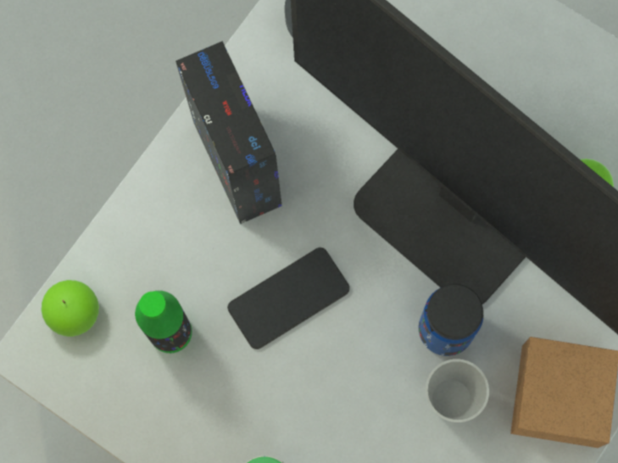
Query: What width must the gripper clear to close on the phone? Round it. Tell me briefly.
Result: Somewhere near 7 cm.
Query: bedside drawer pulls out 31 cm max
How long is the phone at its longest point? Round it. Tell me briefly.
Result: Probably 15 cm.
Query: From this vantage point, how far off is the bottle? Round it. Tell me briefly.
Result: 143 cm from the camera.
